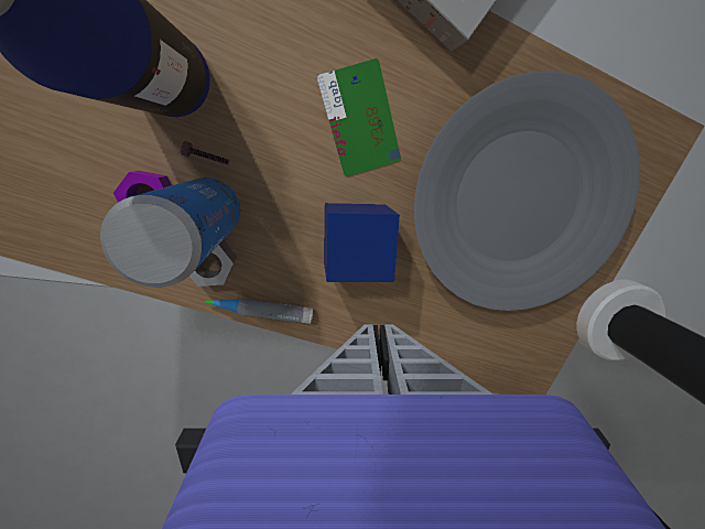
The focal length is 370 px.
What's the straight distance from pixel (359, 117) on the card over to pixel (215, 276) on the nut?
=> Approx. 18.9 centimeters
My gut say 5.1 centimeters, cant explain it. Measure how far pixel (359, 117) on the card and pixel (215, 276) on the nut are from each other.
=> Approx. 18.9 centimeters
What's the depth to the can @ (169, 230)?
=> Approx. 19.9 centimeters
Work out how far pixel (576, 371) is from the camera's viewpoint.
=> Approx. 144 centimeters
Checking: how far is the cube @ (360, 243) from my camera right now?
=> Approx. 29.4 centimeters
